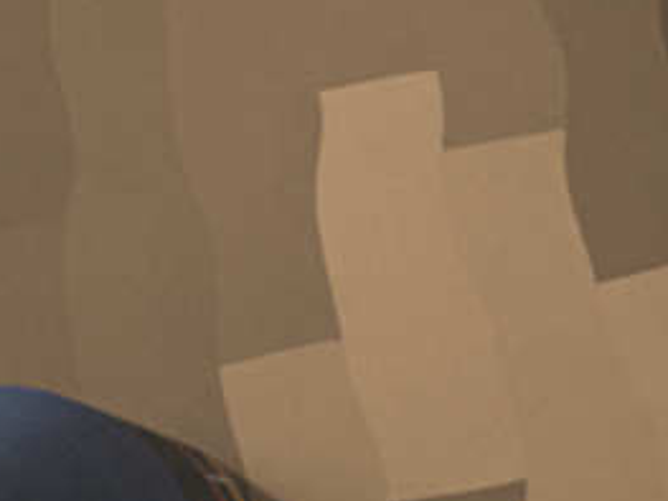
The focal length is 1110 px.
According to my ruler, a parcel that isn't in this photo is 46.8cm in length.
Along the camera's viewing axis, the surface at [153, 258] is 33.4cm out.
